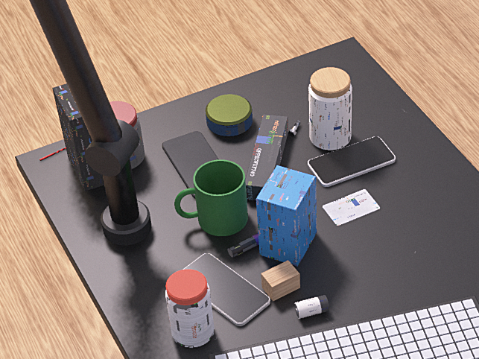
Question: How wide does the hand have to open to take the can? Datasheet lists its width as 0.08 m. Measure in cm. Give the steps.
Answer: Actual span = 8.0 cm (your figure)
So the width is 8.0 cm.
